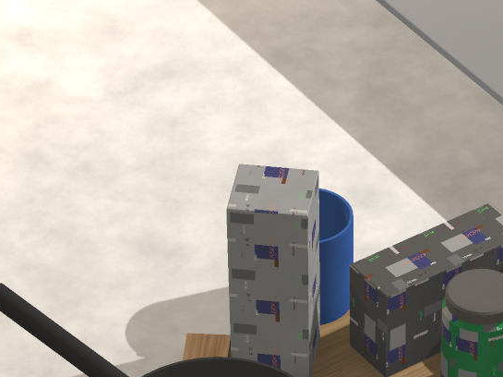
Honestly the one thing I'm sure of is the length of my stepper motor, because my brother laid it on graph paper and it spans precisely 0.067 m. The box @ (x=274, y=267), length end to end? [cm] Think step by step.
Depth ≈ 285.5 cm
Opposite edges: (272, 166), (274, 365)
Apparent span = √((274 - 272)² + (365 - 166)²) = 199 px
Focal length ≈ 3050 px
Physical span = depth · apparent span / focal length = 285.5 · 199 / 3050 = 18.6 cm
